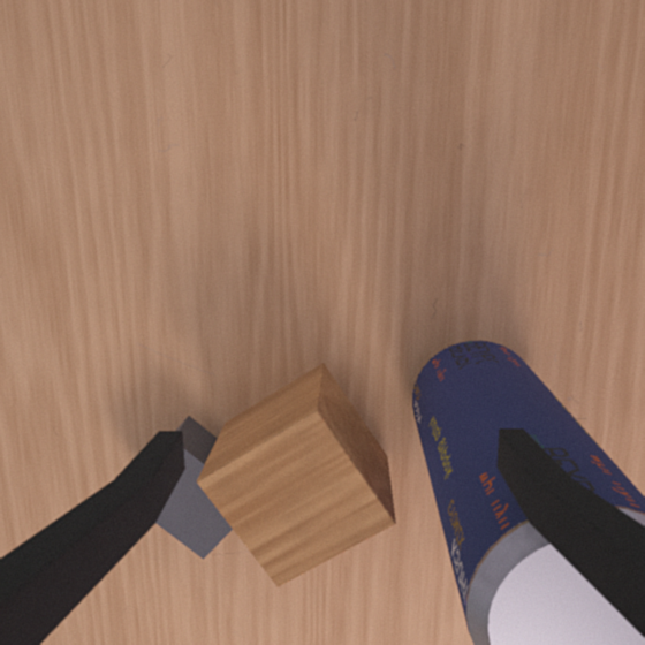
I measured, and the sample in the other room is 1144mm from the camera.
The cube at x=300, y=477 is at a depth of 215mm.
